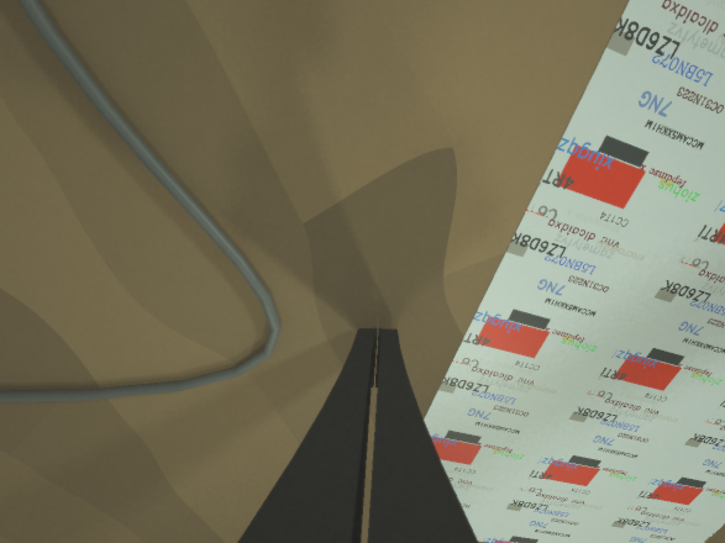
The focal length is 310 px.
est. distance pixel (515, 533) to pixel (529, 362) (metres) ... 0.13
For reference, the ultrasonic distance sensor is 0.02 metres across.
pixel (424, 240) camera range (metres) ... 0.11
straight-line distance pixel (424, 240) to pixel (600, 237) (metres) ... 0.07
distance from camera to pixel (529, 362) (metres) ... 0.14
